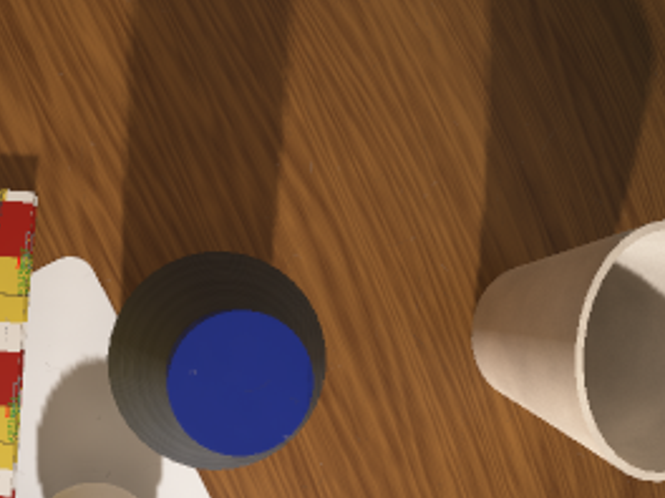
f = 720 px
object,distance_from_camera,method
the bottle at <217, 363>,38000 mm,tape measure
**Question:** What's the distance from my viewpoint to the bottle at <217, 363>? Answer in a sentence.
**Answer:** Roughly 142 mm. The 38000 mm figure must have the wrong number or unit.

